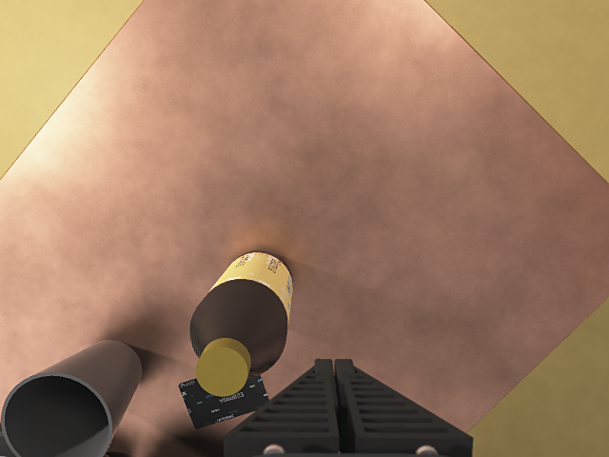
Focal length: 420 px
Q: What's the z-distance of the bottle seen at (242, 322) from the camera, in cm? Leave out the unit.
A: 26.9
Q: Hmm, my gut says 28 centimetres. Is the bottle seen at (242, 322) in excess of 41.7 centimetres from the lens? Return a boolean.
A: false
